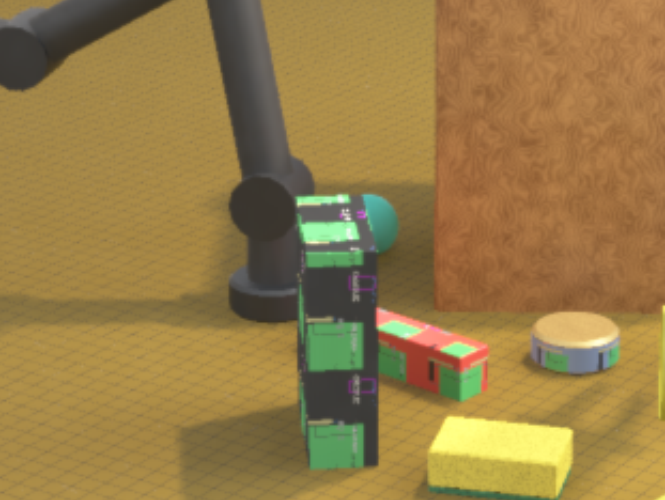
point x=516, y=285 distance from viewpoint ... 2.67 meters
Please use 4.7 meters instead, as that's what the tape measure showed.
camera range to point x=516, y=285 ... 4.7 meters
